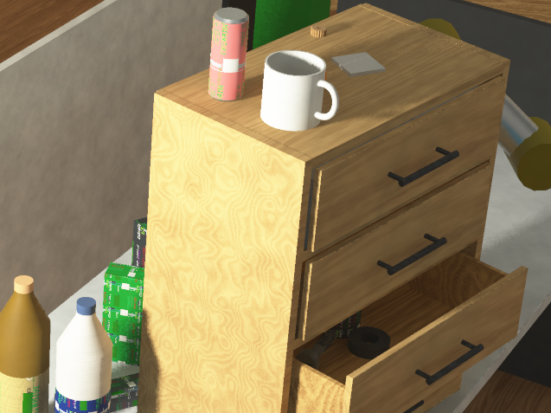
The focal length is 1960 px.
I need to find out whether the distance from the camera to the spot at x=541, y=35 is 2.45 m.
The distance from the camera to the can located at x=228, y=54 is 2.9 m.
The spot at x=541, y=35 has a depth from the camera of 4.22 m.
